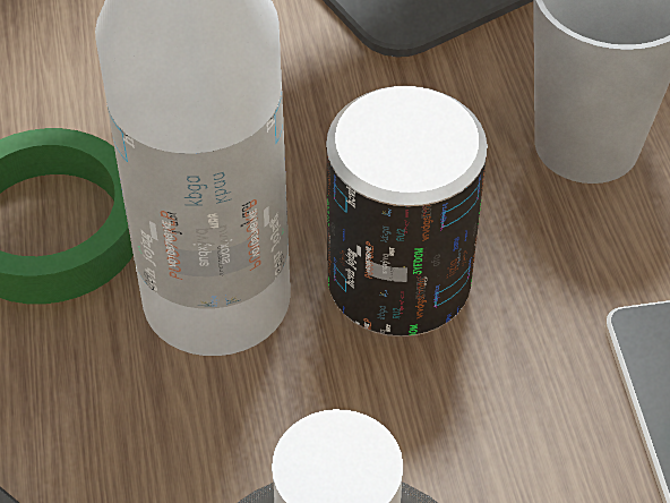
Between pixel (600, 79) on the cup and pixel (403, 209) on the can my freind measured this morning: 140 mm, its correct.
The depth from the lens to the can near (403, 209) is 655 mm.
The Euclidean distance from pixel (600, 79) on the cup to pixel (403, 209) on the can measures 140 mm.
